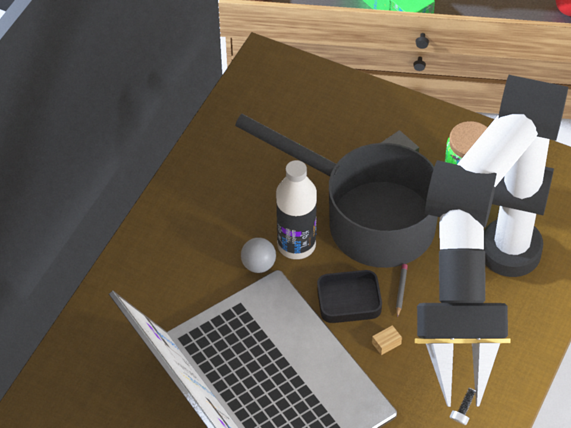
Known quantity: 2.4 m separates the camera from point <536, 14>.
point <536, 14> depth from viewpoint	2.4 m.
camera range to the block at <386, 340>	1.7 m.
